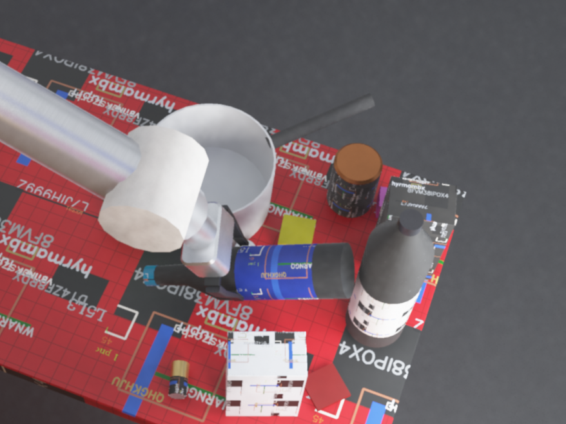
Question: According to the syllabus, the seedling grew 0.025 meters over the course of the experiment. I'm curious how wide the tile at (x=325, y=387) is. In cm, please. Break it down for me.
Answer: Distance ≈ 143.2 cm
Opposite edges: (308, 395), (341, 378)
Span in pixels = √((341 - 308)² + (395 - 378)²) = 37 px
Focal length ≈ 990 px
Actual span = distance × span in pixels / focal length = 143.2 × 37 / 990 = 5.4 cm
